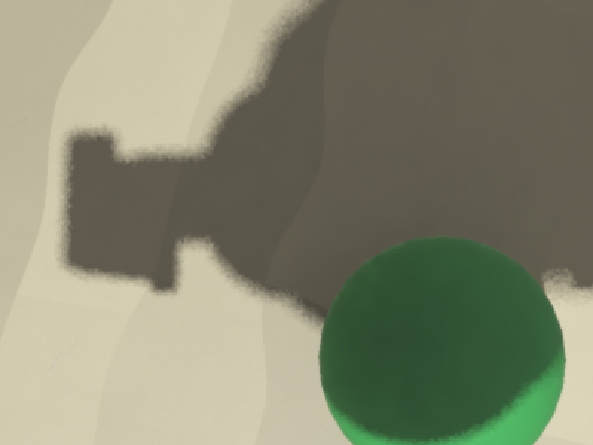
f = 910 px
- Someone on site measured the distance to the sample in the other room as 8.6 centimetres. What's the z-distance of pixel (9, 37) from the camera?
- Pixel (9, 37) sits about 24 centimetres away.
